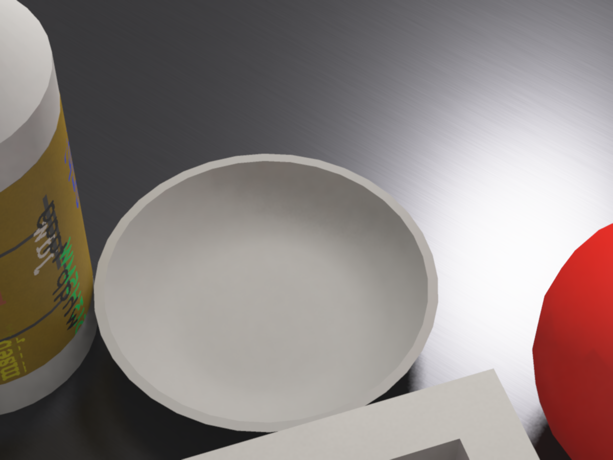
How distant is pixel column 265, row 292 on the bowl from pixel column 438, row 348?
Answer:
Around 55 mm.
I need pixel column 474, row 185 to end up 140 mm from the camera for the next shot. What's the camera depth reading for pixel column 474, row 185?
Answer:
Around 465 mm.
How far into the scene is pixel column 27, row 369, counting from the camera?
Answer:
Around 398 mm.
